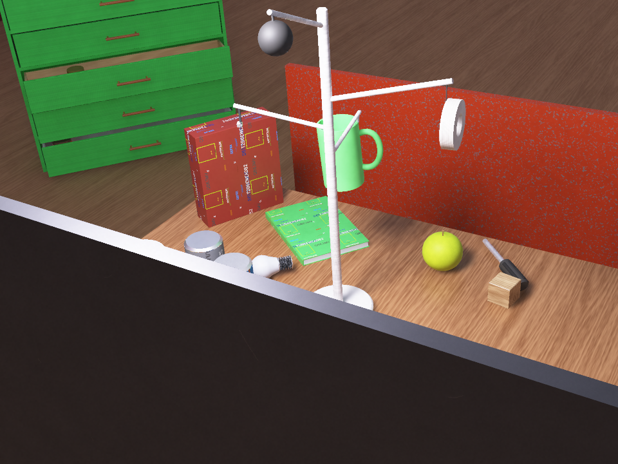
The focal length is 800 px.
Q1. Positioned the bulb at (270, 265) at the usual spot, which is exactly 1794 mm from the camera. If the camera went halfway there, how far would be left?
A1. 897 mm

